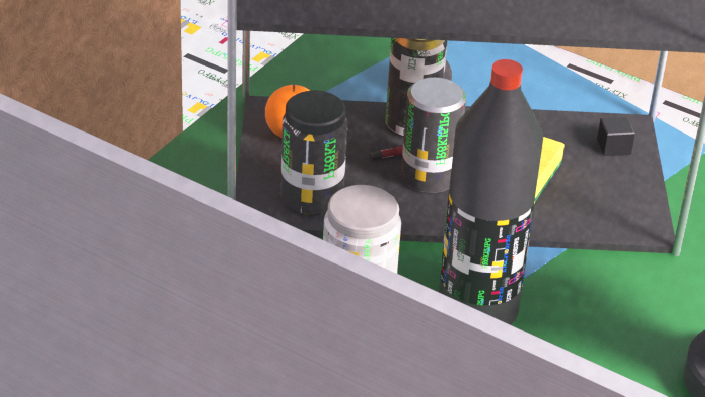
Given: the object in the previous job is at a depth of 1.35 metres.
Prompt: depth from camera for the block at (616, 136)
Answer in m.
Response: 2.1

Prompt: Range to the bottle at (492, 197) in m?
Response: 1.77

